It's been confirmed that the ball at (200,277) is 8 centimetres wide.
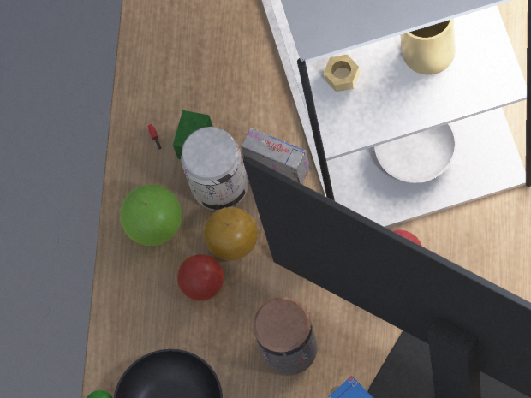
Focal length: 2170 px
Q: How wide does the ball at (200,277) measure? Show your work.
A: Actual size ≈ 8.0 cm (given)
Answer: 8.0 cm
